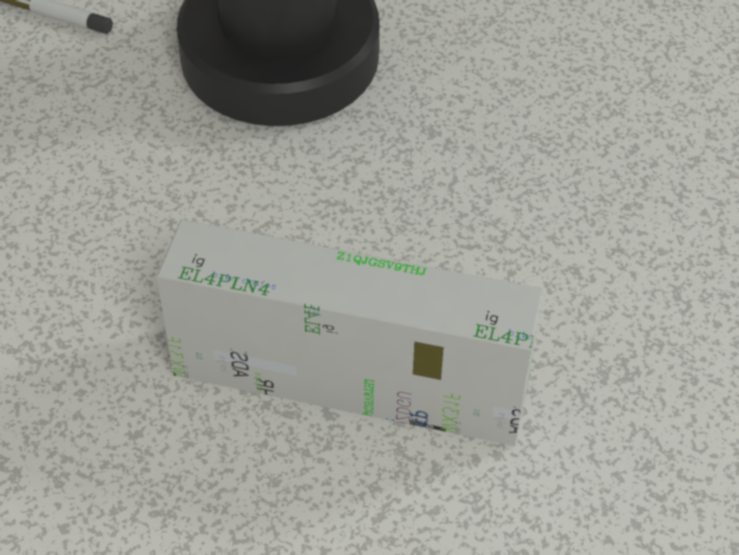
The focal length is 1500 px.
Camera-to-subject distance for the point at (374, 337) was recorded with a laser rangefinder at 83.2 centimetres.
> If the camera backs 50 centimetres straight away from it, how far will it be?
133.2 centimetres
